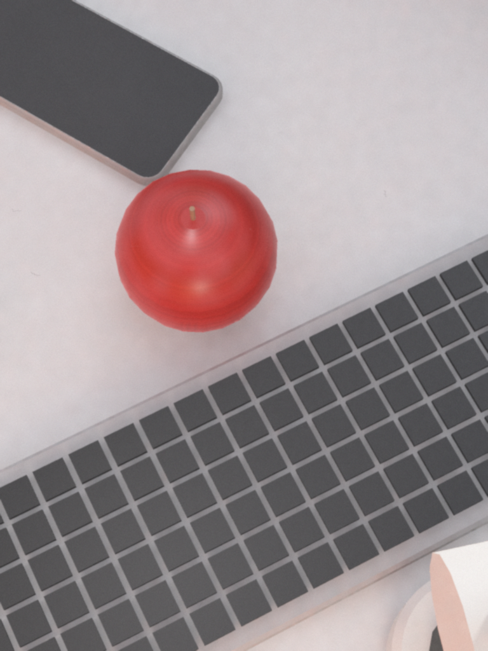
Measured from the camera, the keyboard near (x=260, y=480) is 22.9 inches away.
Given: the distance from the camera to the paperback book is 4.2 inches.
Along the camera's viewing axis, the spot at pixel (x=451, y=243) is 25.3 inches out.
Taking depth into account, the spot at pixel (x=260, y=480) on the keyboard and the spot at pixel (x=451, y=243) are 6.6 inches apart.
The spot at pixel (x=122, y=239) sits 22.9 inches from the camera.
